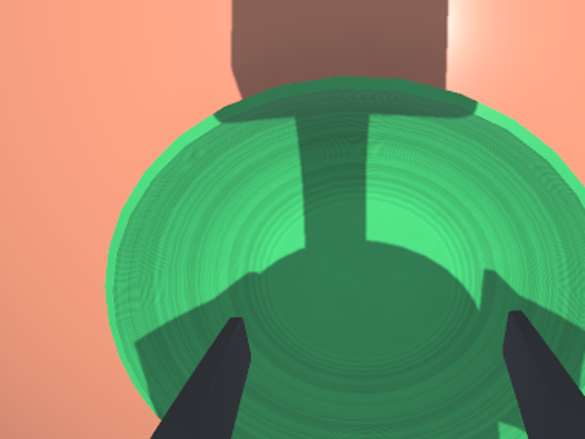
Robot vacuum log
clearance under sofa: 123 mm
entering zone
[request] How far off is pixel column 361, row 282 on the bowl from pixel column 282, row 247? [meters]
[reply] ~0.032 m.
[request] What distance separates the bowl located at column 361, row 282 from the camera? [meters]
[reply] ~0.168 m.
